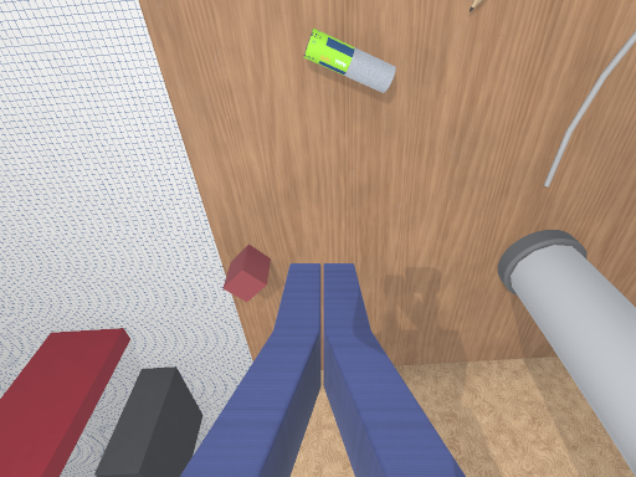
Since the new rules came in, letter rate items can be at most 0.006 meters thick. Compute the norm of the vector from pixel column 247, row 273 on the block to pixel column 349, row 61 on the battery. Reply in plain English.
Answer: I'd say 0.217 meters.
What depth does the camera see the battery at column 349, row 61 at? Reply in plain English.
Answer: Maybe 0.255 meters.
